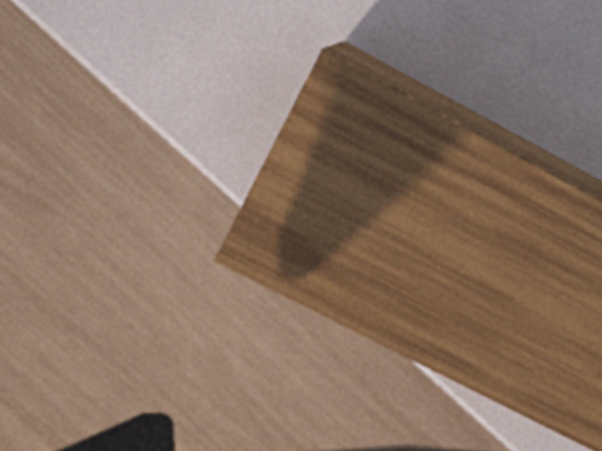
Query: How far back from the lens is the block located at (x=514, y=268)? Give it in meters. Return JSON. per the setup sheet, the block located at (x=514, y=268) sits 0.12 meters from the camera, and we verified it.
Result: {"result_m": 0.12}
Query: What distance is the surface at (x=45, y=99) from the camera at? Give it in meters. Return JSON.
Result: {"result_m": 0.969}
